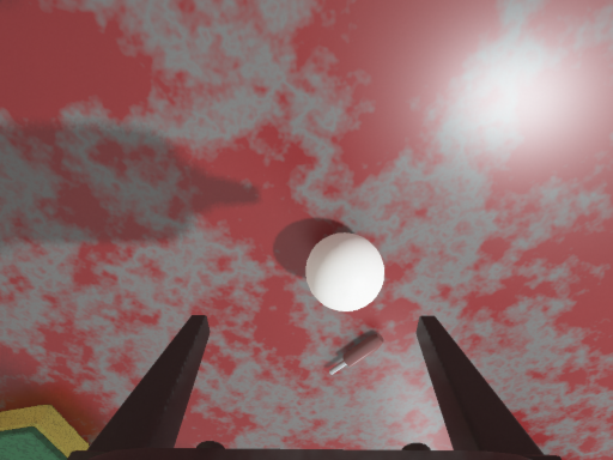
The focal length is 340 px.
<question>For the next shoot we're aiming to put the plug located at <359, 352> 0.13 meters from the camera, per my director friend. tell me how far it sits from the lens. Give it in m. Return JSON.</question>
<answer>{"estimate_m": 0.237}</answer>
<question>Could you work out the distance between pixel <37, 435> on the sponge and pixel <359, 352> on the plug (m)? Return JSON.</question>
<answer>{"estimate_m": 0.259}</answer>
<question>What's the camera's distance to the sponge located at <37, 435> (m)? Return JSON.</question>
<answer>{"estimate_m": 0.263}</answer>
